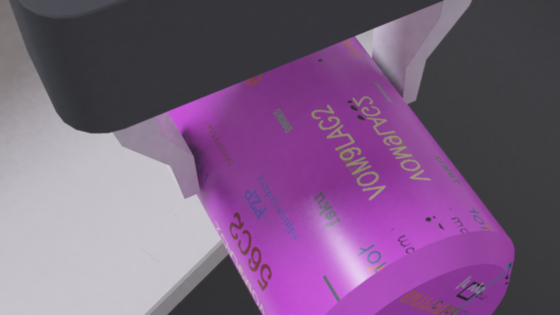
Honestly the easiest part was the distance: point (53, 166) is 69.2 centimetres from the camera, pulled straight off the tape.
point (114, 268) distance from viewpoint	65.3 centimetres
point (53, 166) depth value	69.2 centimetres
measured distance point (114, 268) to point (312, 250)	43 centimetres
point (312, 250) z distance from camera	24.3 centimetres
